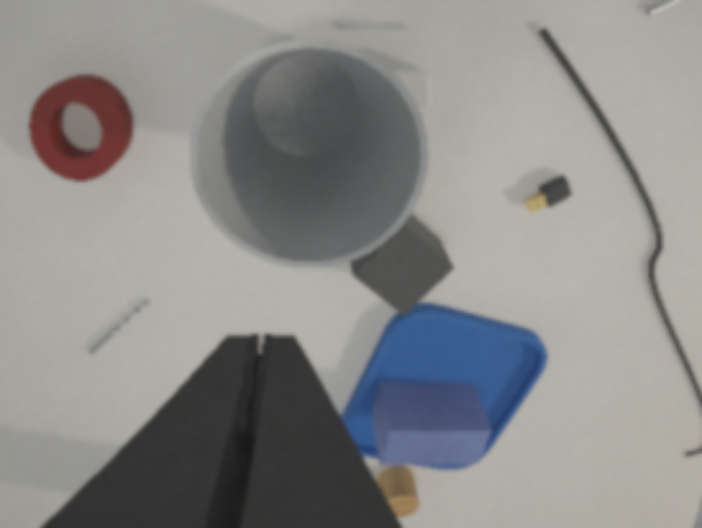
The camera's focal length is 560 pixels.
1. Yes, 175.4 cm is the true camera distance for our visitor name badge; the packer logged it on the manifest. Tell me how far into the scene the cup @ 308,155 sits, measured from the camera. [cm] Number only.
30.7
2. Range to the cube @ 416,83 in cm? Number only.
27.9
